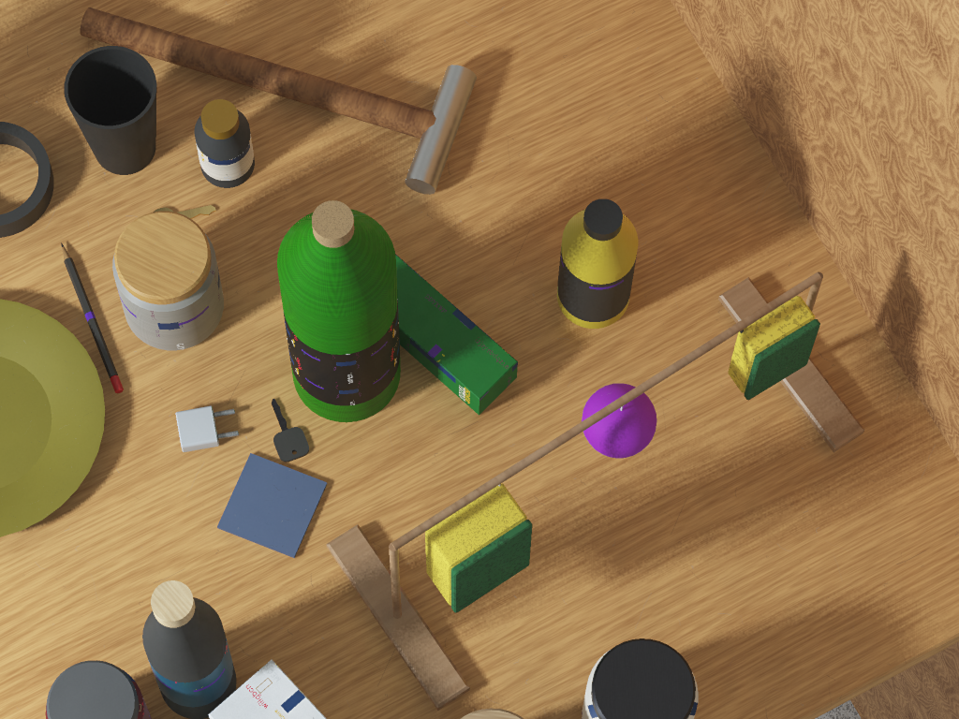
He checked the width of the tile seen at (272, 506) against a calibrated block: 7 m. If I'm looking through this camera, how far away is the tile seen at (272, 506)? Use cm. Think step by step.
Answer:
7 m can't be right, so I'll go by the picture.
True size ≈ 6.7 cm
Edge pixels: (233, 490), (310, 520)
Apparent size = sqrt((310 - 233)^2 + (520 - 490)^2) = 83 px
Focal length ≈ 2890 px
Depth = focal length * true size / apparent size = 2890 * 6.7 / 83 = 233.3 cm
